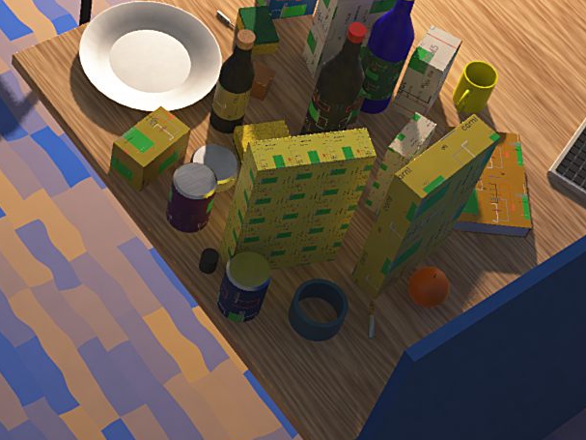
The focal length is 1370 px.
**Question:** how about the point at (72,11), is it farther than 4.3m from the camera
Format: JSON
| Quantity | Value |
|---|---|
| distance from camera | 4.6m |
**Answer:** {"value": true}

